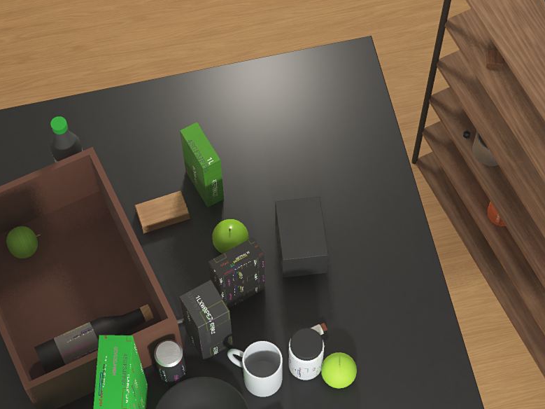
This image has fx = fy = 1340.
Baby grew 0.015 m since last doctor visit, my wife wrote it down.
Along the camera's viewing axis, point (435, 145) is 3.5 m out.
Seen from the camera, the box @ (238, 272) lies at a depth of 2.53 m.
